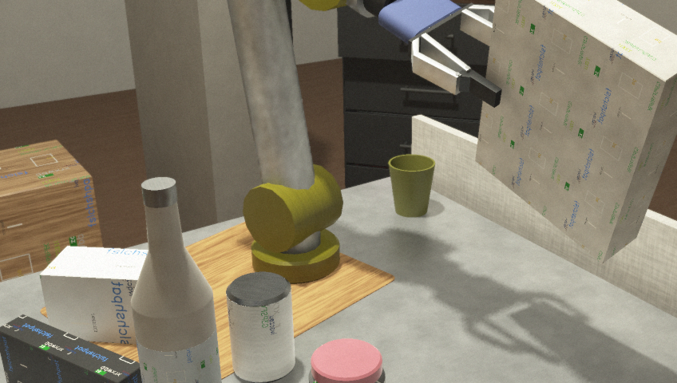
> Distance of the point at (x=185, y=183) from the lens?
About 2.399 m
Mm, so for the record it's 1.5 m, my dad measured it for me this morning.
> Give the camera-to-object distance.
1.5 m
